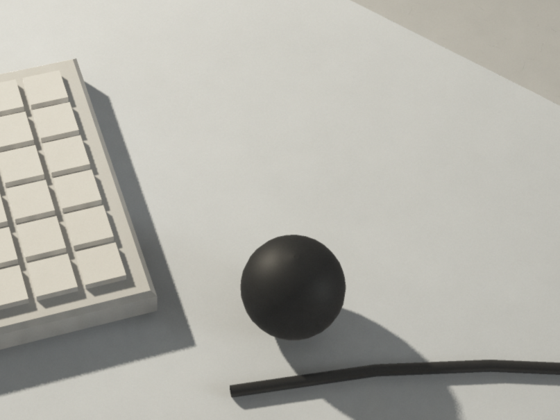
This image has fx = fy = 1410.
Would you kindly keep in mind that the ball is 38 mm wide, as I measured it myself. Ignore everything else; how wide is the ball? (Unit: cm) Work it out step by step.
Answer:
Actual size ≈ 3.8 cm (your figure)
No estimate is needed, so the answer is 3.8 cm.
